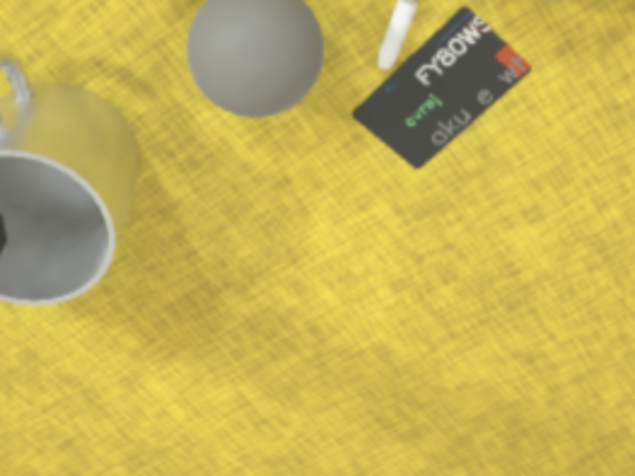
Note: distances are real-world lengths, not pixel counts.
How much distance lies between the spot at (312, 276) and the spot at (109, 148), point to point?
around 15.8 cm

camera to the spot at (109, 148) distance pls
around 41.9 cm

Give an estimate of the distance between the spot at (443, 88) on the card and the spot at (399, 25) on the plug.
around 4.8 cm

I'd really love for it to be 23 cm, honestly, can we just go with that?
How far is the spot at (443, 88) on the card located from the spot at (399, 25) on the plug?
around 4.8 cm

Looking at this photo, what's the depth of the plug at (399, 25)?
around 41.1 cm

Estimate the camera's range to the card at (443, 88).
around 44.2 cm

